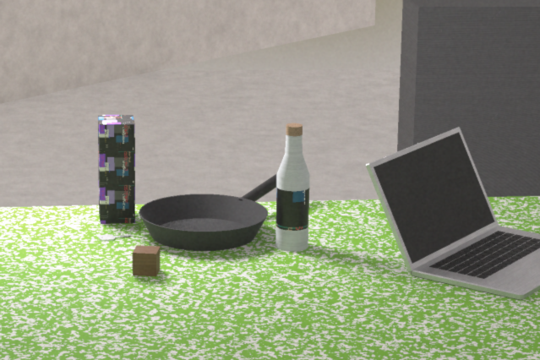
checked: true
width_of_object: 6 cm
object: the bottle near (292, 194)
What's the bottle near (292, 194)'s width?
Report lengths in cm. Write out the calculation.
Physical size = 6.0 cm (as stated)
No estimate is needed, so the answer is 6.0 cm.
